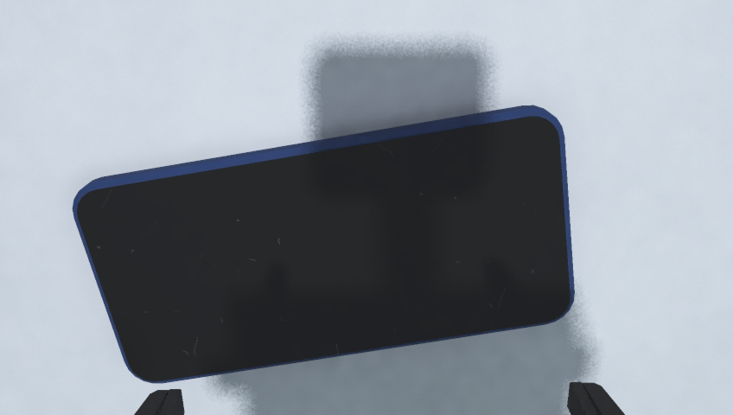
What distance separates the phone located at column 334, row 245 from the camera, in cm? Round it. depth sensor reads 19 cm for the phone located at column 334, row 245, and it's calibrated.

19 cm

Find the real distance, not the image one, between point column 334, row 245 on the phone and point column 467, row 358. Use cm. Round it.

6 cm

